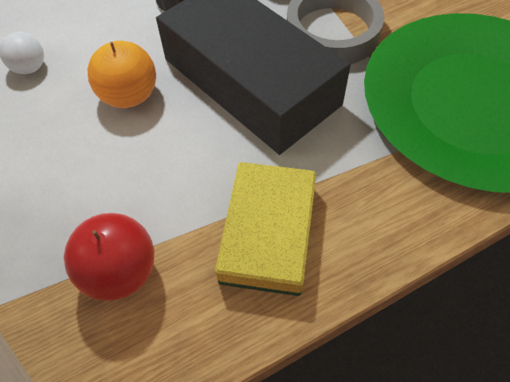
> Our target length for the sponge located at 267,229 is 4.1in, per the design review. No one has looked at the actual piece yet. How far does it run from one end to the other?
4in
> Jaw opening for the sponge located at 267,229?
2.5in
